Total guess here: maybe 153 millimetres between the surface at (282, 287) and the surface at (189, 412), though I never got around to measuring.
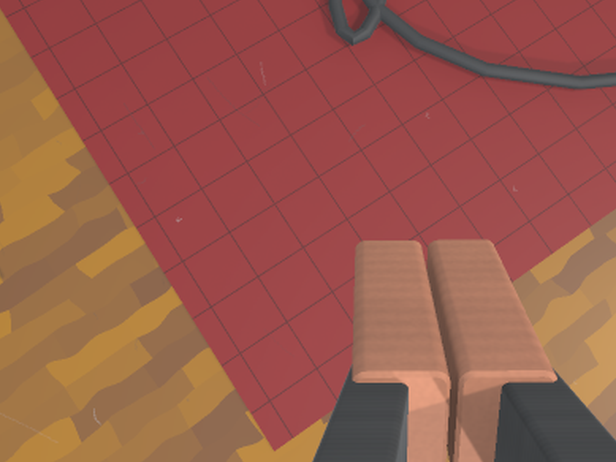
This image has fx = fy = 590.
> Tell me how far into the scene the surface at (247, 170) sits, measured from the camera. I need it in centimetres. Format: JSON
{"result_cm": 27}
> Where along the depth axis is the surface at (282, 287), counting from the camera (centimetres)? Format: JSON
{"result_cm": 26.2}
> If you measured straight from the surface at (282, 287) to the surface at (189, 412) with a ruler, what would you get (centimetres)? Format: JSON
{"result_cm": 6.4}
